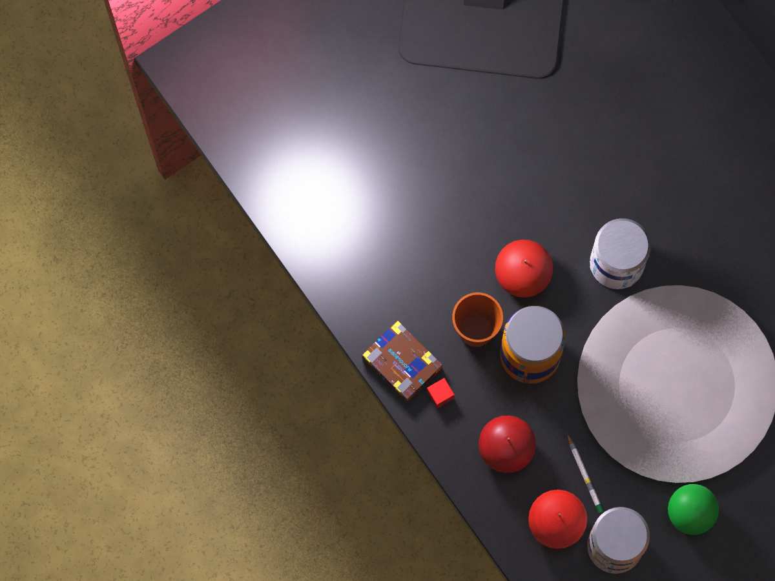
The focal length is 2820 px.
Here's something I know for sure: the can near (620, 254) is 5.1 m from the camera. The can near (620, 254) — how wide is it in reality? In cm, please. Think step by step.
Depth ≈ 510.0 cm (given)
Edge pixels: (593, 245), (646, 262)
Apparent size = sqrt((646 - 593)^2 + (262 - 245)^2) = 56 px
True size = depth * apparent size / focal length = 510.0 * 56 / 2820 = 10.1 cm
